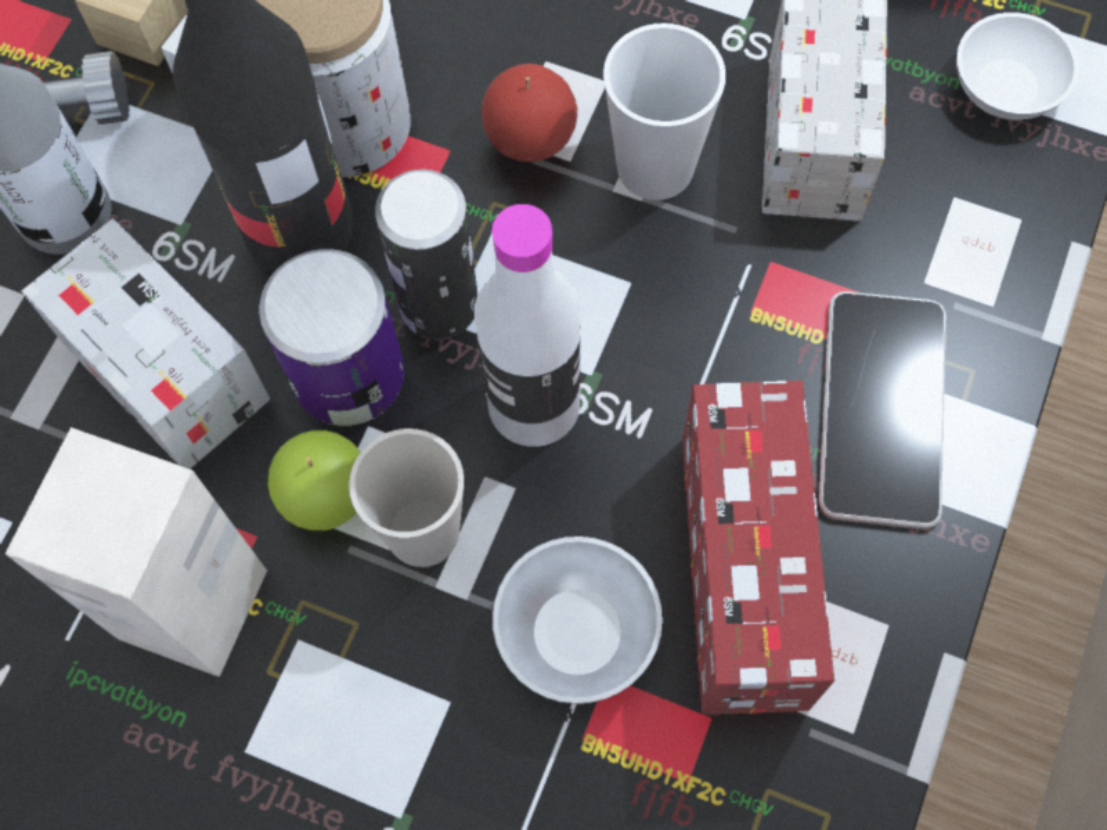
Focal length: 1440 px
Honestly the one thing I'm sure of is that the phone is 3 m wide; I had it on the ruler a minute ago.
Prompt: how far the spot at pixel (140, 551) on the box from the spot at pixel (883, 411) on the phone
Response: 18.6 in.

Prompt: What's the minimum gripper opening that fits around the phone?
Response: It looks closer to 3 in, so I'd double-check that 3 m.

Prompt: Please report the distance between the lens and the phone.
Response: 36.3 in.

